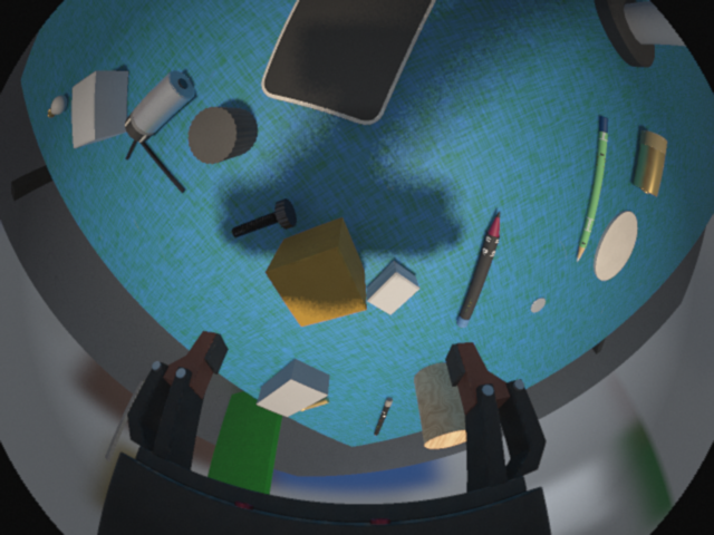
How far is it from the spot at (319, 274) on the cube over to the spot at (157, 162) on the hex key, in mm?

152 mm

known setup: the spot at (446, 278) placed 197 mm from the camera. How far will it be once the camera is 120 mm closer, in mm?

77 mm

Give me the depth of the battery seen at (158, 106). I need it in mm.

97 mm

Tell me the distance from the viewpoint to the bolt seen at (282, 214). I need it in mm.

148 mm

